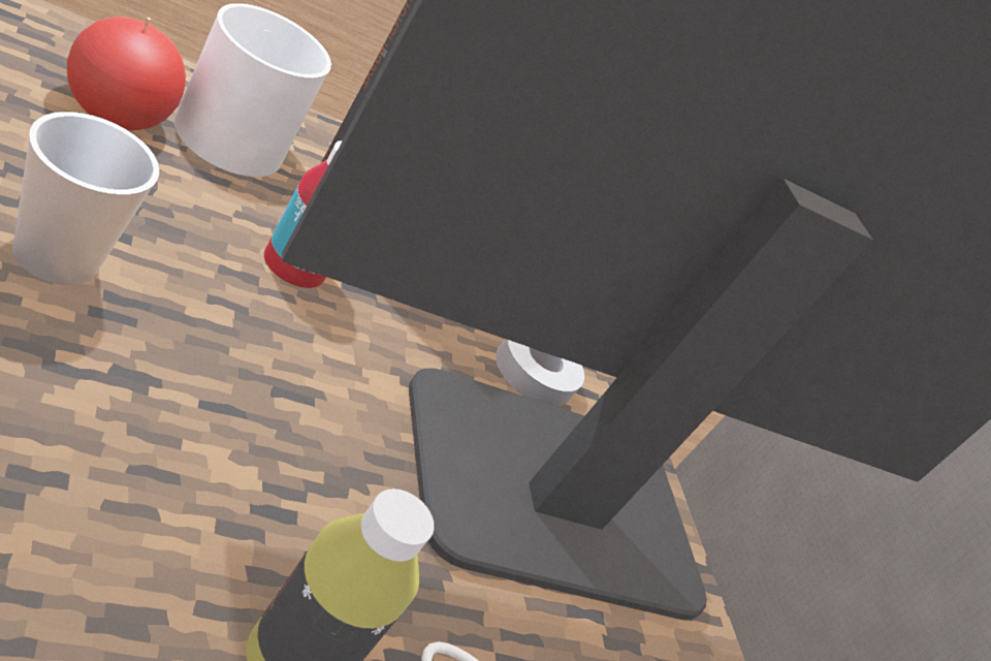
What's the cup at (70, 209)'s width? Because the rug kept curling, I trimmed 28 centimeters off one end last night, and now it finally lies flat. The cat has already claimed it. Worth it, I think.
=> Approximately 6.4 centimeters.
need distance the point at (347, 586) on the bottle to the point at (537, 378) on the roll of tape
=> Approximately 35.1 centimeters.
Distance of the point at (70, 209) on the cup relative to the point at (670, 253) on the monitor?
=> Approximately 34 centimeters.
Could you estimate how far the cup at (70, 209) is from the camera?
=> Approximately 58.8 centimeters.
